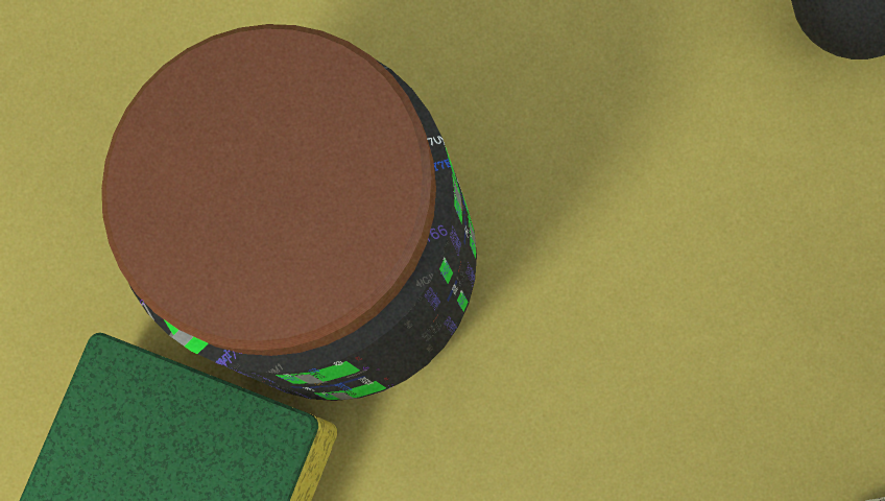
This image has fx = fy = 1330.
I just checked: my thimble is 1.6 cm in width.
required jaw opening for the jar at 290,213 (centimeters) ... 9
